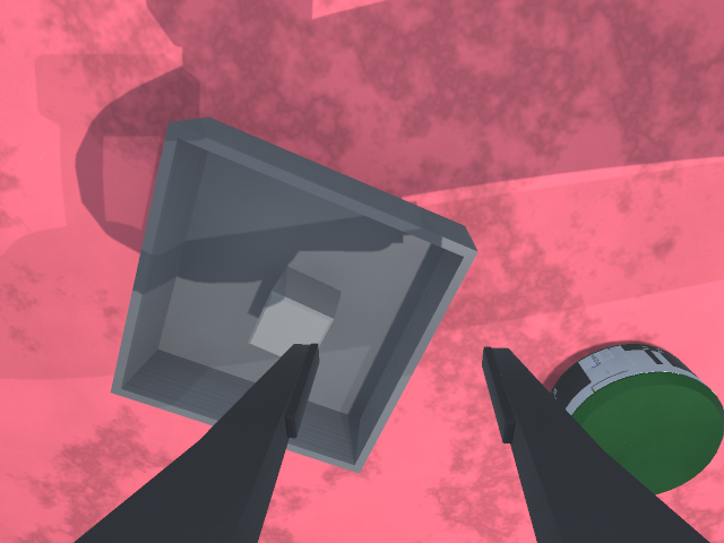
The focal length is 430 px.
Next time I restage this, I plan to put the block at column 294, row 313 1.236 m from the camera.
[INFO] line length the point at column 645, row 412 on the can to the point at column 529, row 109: 0.162 m
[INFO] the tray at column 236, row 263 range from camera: 0.232 m
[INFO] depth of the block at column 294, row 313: 0.205 m
